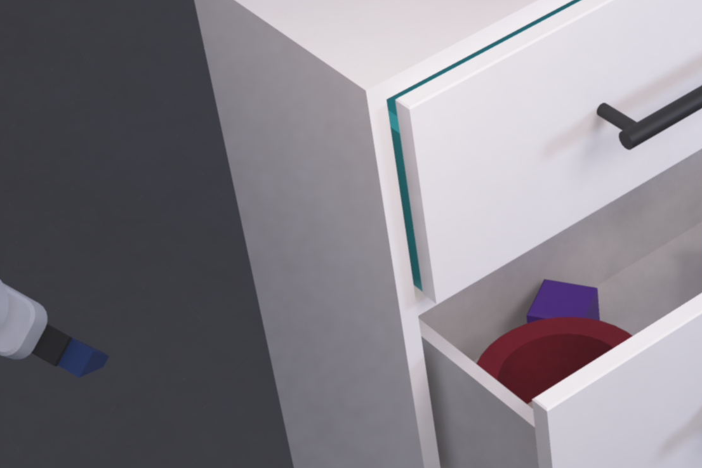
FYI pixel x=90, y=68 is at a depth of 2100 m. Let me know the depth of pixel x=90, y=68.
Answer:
That 2100 m doesn't fit this picture. I'd estimate 2112 mm.
